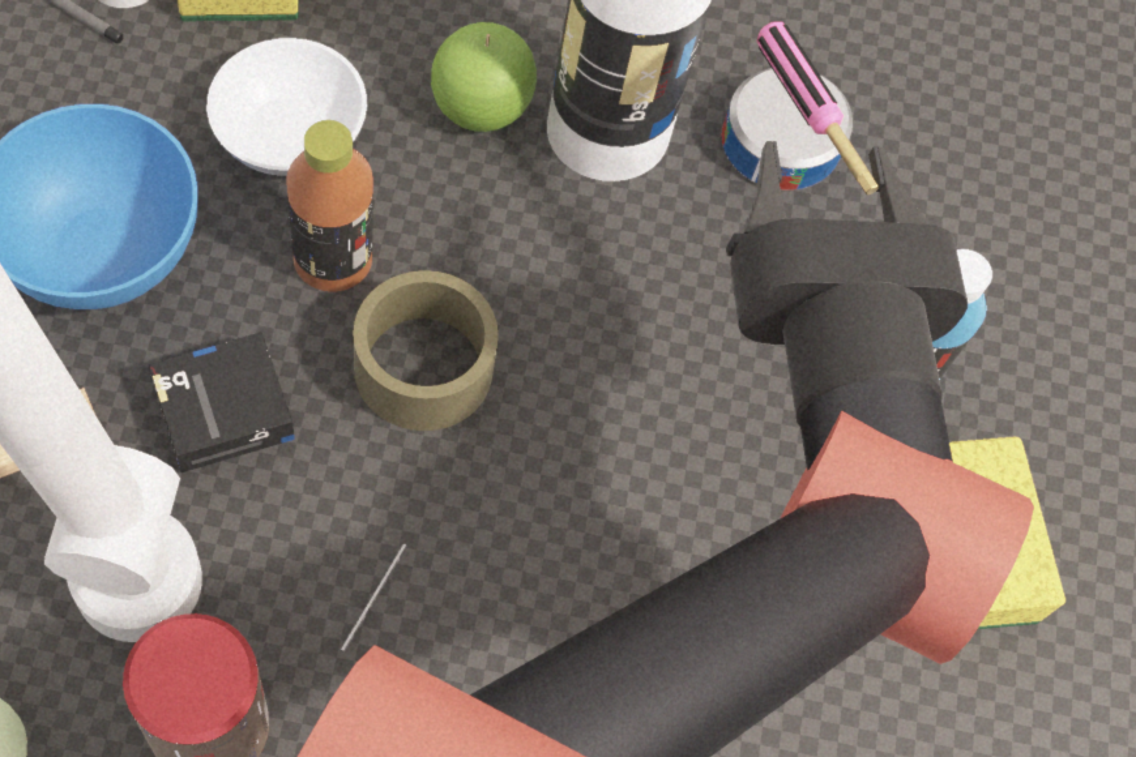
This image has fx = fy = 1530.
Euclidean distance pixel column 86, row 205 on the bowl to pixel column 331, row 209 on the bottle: 20.7cm.
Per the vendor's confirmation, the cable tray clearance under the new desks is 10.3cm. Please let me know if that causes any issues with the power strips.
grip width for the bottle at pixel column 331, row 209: 5.2cm.
